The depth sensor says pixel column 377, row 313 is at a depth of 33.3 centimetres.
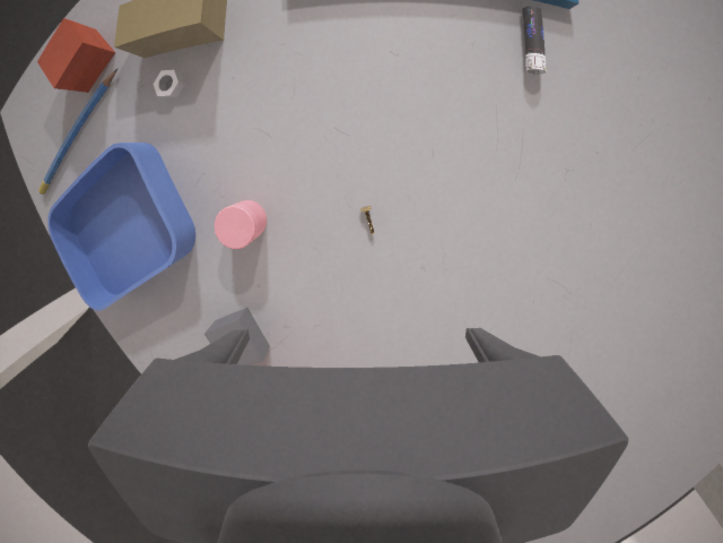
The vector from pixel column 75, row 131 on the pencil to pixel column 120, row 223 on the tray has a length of 12.4 centimetres.
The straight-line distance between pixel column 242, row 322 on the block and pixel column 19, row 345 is 157.1 centimetres.
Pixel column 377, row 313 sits 33.3 centimetres from the camera.
